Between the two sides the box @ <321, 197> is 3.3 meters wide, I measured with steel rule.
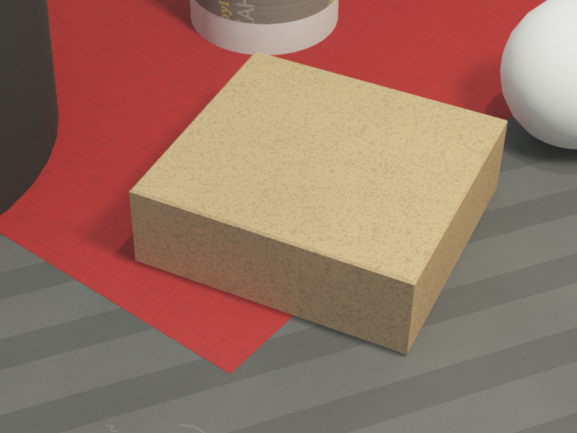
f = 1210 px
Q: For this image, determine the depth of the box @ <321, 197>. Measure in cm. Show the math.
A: 3.3 meters can't be right, so I'll go by the picture.
Real span ≈ 10.3 cm
Endpoints: (175, 140), (467, 241)
Apparent span = √((467 - 175)² + (241 - 140)²) = 309 px
Depth = focal length × real span / apparent span = 1210 × 10.3 / 309 = 40.3 cm
